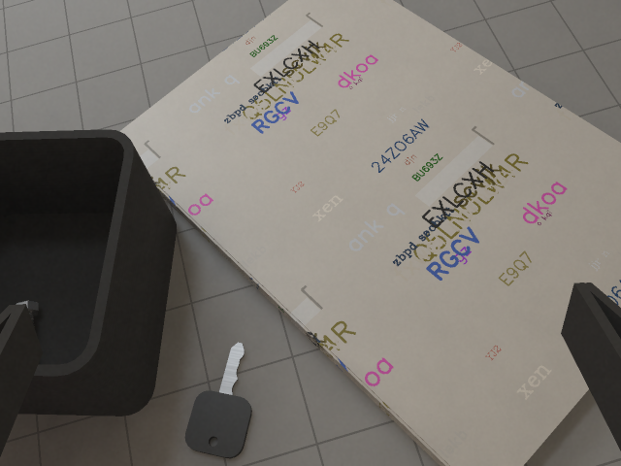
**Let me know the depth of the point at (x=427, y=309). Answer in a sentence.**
In camera coordinates, the point at (x=427, y=309) has a depth of 27.5cm.

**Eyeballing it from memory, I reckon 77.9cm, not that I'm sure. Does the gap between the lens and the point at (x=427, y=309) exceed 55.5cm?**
No

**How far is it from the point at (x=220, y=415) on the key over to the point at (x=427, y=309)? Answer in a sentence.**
From the point at (x=220, y=415) on the key to the point at (x=427, y=309) it is 9.7cm.

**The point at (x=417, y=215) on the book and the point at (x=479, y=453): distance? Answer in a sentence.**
Going straight from the point at (x=417, y=215) on the book to the point at (x=479, y=453) covers 10.4cm.

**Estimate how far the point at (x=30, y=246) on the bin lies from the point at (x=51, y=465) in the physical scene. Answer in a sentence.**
From the point at (x=30, y=246) on the bin to the point at (x=51, y=465) it is 10.5cm.

